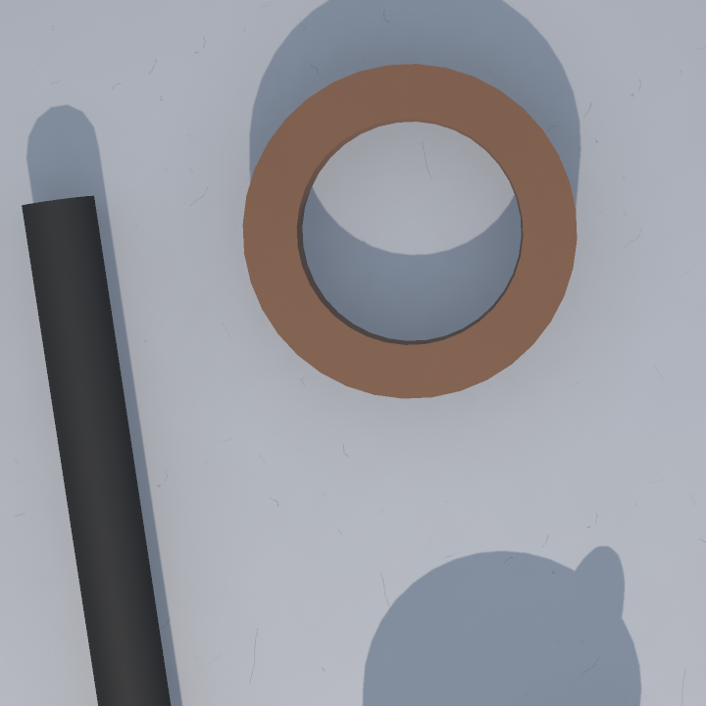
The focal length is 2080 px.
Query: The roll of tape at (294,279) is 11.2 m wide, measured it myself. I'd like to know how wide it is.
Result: It looks closer to 11.2cm, so I'd double-check that 11.2 m.
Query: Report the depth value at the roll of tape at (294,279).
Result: 70cm
